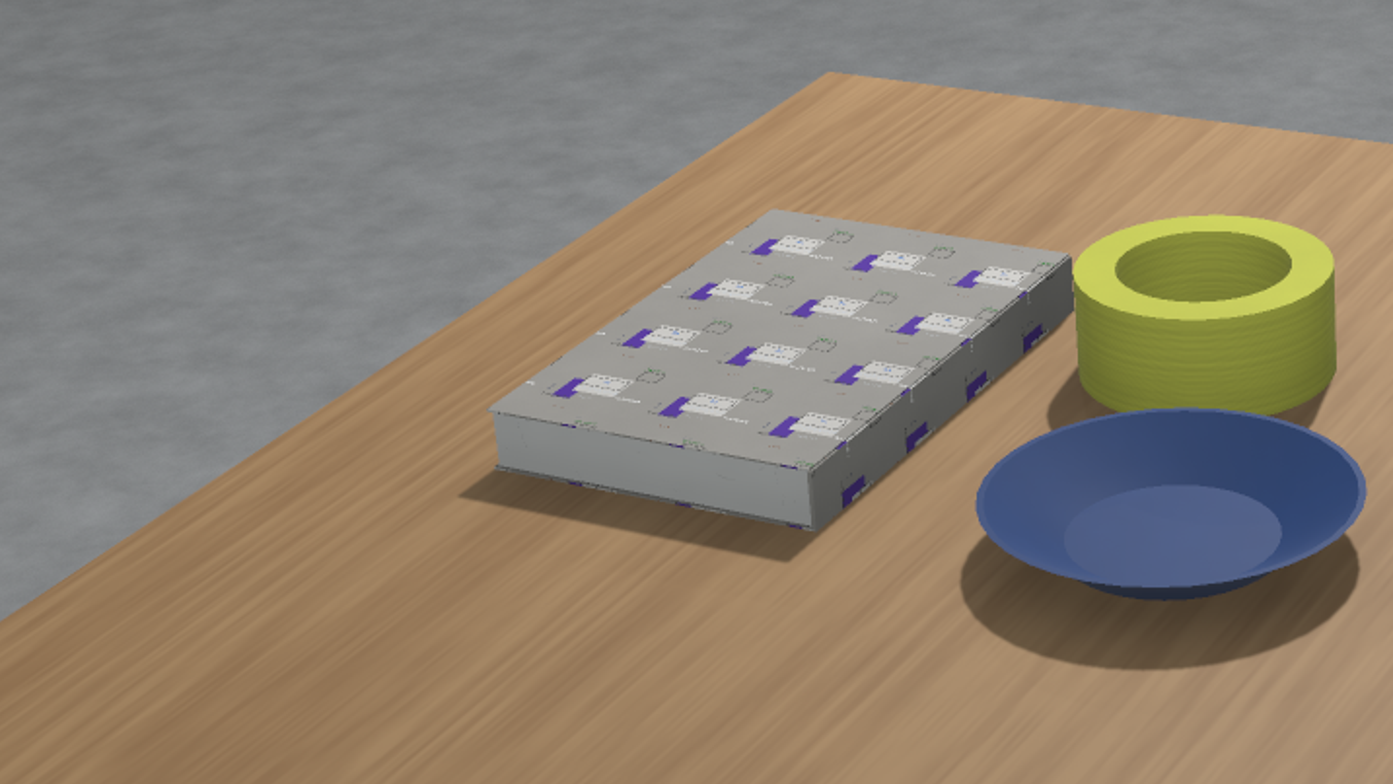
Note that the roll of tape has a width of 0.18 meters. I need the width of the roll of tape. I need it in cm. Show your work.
Actual size ~ 18.0 cm (from the question)
No estimate is needed, so the answer is 18.0 cm.
